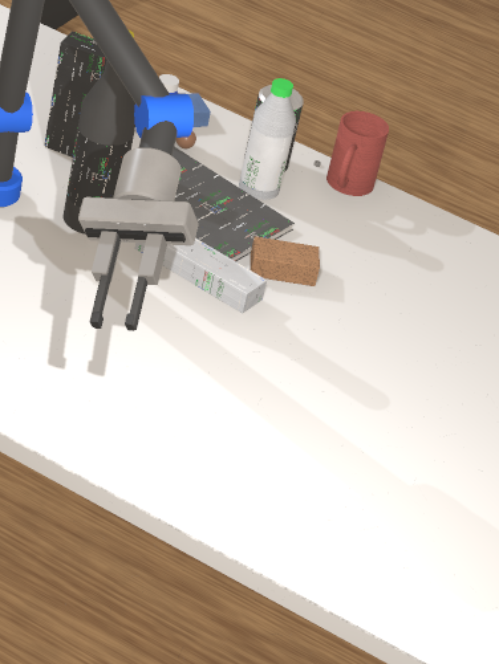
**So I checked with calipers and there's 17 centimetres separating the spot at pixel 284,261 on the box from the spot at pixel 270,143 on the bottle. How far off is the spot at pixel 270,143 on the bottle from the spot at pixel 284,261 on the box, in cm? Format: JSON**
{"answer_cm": 17}

